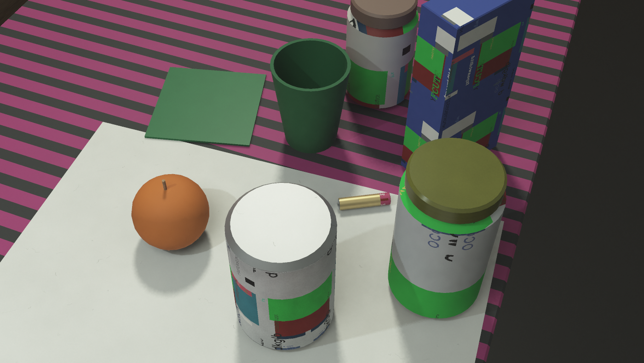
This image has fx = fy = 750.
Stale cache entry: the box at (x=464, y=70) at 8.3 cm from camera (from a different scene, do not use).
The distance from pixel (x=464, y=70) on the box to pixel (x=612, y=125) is 162.4 cm.
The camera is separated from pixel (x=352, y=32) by 66.3 cm.
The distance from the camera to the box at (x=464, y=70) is 56.4 cm.
